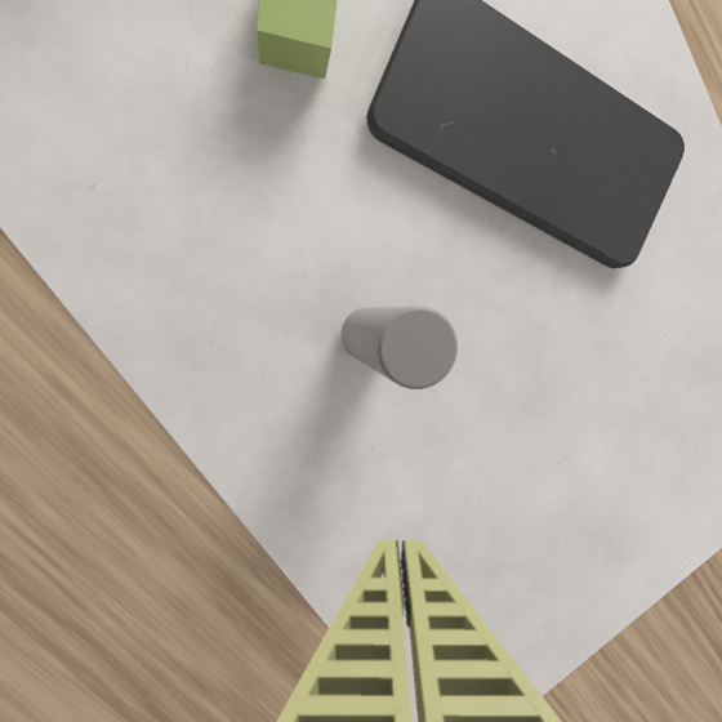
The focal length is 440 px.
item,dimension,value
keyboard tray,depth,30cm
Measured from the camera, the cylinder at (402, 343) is 12.6cm away.
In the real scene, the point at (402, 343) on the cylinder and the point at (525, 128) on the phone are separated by 13.4cm, point to point.
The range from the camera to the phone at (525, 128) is 19.5cm.
